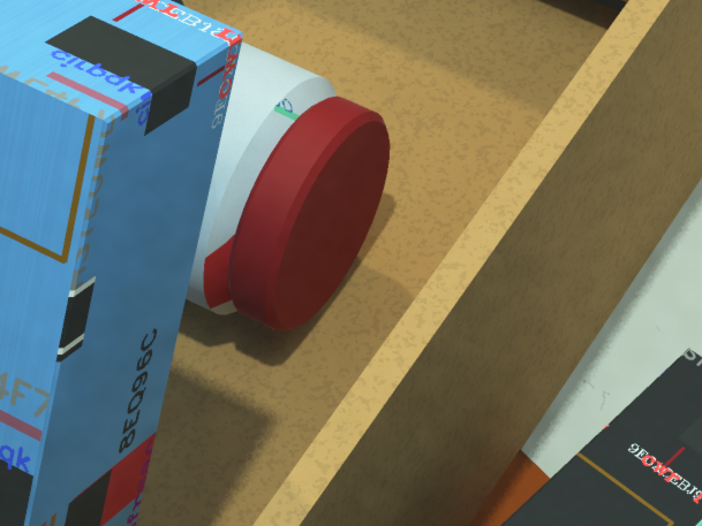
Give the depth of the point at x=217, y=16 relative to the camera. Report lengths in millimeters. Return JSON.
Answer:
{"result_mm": 911}
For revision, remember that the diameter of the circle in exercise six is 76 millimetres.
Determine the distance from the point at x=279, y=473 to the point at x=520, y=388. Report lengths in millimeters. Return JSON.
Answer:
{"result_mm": 73}
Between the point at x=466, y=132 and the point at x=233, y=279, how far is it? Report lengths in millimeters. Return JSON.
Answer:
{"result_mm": 117}
